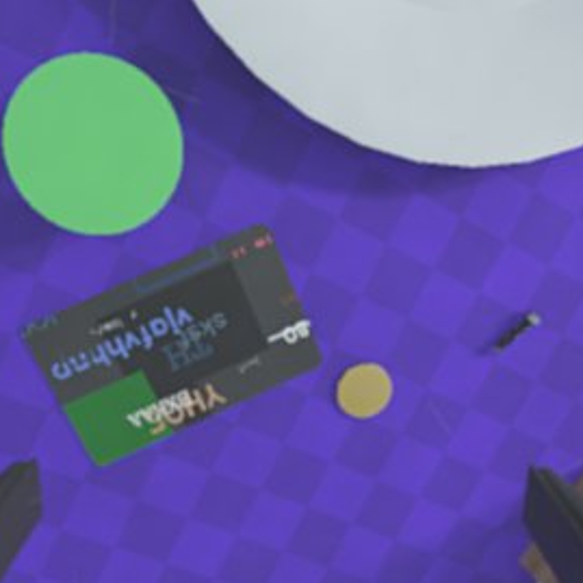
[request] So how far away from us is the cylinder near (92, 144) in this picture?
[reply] 17.5 cm
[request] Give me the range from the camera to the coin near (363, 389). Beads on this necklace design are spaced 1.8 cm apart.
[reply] 25 cm
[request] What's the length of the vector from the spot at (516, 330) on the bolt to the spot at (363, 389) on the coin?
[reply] 6 cm
